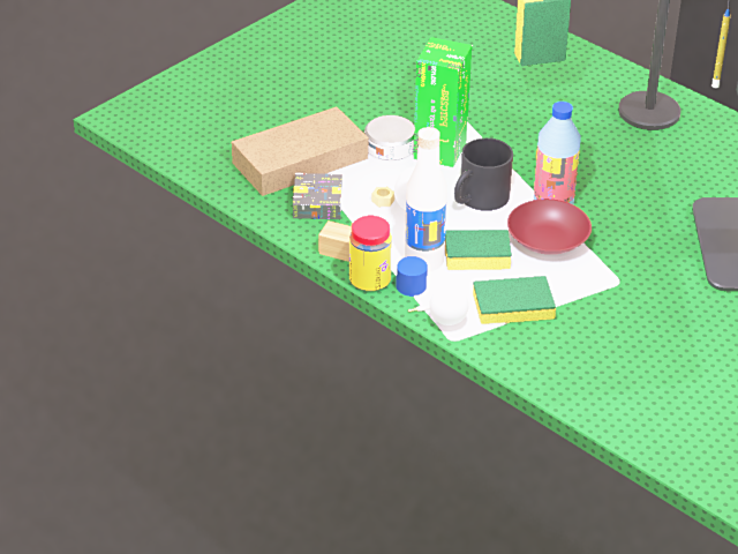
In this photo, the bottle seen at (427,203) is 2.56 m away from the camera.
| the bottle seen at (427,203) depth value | 2.56 m |
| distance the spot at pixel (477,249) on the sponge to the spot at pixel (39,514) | 1.17 m |
